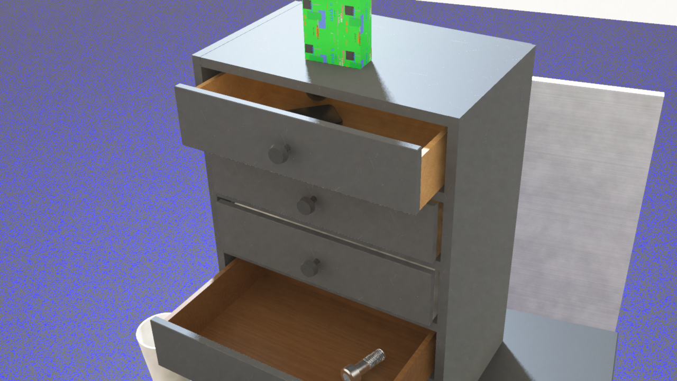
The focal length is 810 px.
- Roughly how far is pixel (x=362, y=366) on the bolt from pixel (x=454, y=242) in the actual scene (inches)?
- approximately 10.5 inches
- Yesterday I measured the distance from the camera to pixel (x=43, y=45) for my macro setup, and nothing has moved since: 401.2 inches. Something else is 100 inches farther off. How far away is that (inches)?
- 501.2 inches
